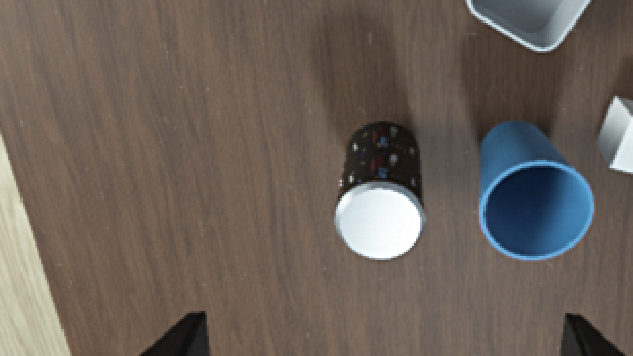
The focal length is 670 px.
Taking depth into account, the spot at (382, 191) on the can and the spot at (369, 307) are 23.5 centimeters apart.
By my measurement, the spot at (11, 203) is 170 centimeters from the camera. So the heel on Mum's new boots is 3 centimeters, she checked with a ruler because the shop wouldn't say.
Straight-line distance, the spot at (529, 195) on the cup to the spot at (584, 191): 8.6 centimeters.
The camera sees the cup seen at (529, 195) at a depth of 56.4 centimeters.
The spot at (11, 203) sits 170 centimeters from the camera.
